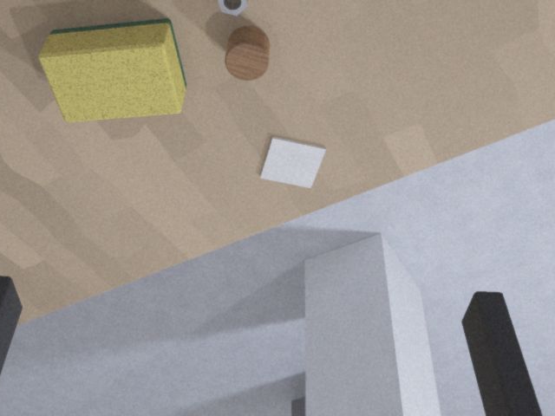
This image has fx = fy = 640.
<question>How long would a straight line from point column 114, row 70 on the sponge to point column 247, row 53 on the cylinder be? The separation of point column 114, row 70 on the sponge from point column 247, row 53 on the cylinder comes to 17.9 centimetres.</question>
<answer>17.9 centimetres</answer>
